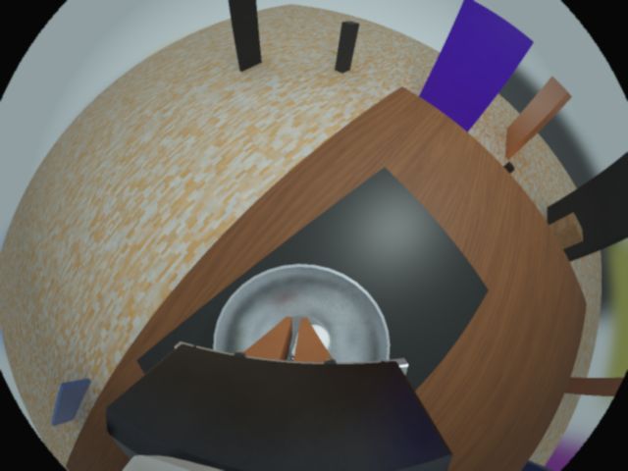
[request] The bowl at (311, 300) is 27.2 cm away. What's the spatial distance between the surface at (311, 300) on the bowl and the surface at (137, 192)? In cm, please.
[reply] Roughly 148.5 cm
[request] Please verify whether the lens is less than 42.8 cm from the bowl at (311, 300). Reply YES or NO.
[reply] YES
